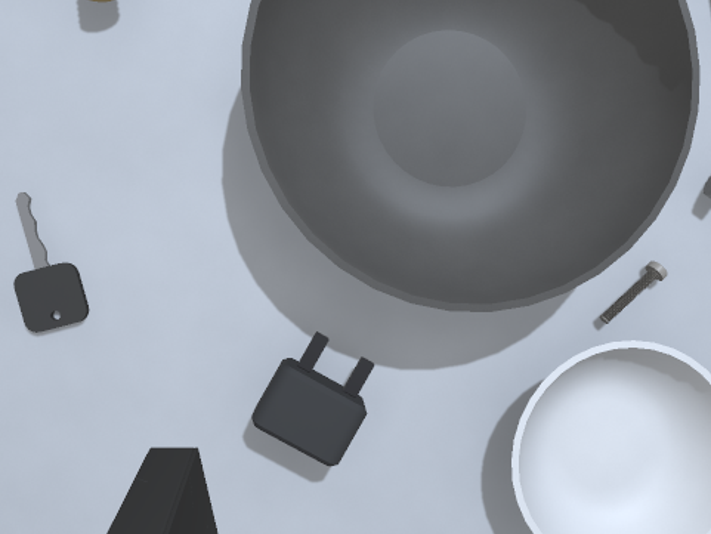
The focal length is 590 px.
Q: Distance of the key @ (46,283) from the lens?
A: about 24.9 cm
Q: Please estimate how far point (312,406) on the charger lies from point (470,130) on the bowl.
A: about 13.6 cm
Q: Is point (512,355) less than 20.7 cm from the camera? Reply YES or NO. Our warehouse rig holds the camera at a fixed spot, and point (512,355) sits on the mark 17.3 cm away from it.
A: YES
